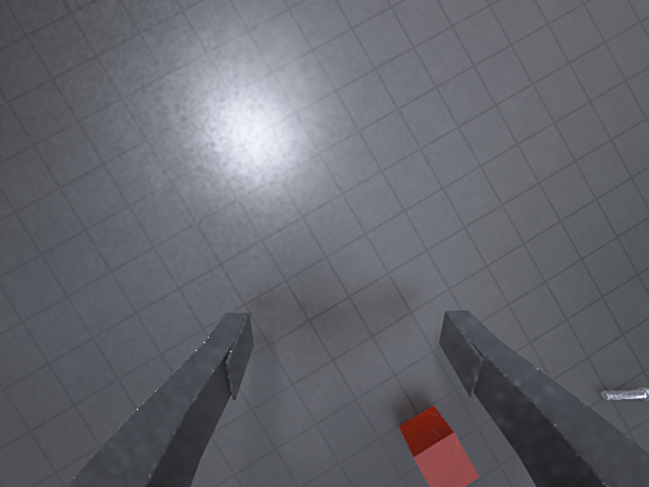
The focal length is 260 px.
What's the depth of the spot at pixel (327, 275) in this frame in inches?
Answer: 5.5 inches
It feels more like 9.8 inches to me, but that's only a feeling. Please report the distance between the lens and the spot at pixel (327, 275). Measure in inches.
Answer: 5.5 inches
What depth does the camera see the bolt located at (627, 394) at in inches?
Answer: 5.6 inches
